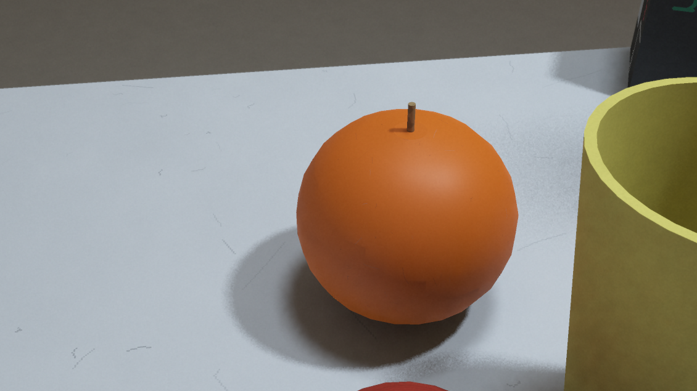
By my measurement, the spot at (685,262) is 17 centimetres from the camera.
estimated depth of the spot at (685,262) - 17 centimetres.
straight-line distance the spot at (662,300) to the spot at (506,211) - 9.1 centimetres.
